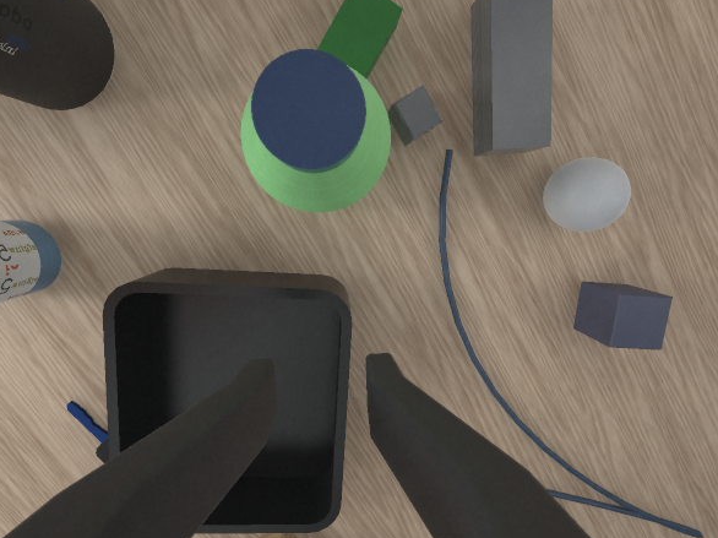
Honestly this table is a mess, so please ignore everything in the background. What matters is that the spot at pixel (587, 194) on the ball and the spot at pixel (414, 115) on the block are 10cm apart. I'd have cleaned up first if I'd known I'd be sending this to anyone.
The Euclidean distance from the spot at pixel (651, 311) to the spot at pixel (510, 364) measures 9cm.
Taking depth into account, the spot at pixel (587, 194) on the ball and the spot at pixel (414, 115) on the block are 10cm apart.
